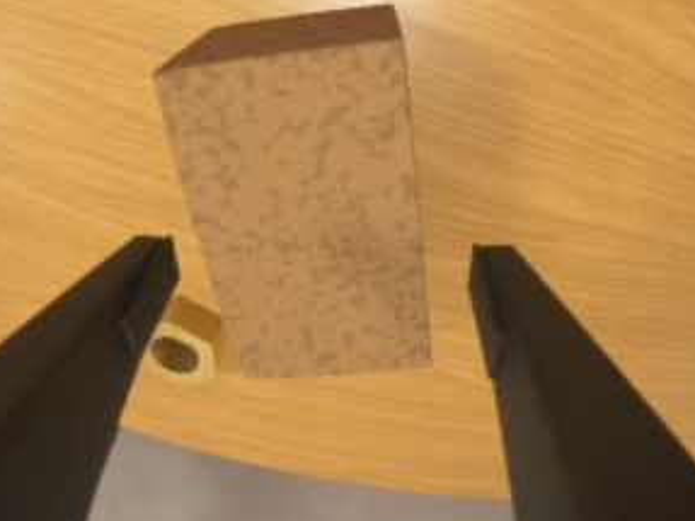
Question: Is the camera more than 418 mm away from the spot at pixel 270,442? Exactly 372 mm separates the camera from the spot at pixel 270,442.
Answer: Nope.

